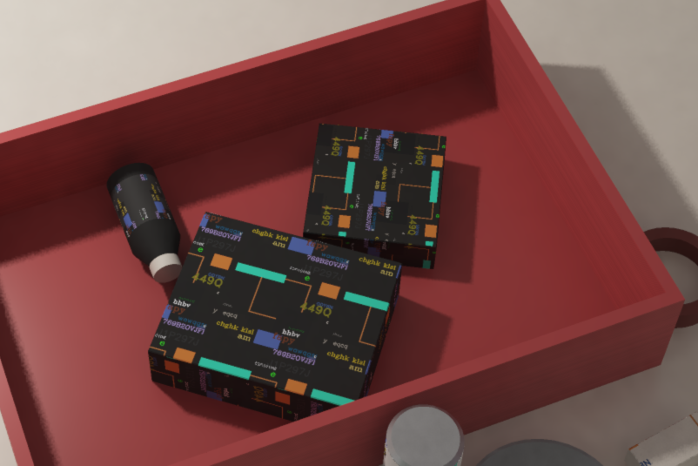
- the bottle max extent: 0.4 feet
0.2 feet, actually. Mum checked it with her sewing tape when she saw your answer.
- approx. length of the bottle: 0.2 feet
